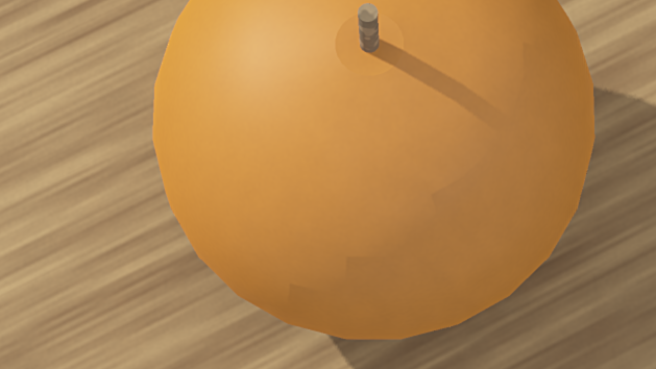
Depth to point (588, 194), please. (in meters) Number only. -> 0.342
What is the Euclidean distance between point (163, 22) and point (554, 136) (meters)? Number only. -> 0.081
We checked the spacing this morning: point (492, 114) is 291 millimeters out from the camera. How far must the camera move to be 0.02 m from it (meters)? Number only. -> 0.271
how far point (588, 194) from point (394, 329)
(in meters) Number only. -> 0.05
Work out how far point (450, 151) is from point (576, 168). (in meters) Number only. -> 0.023
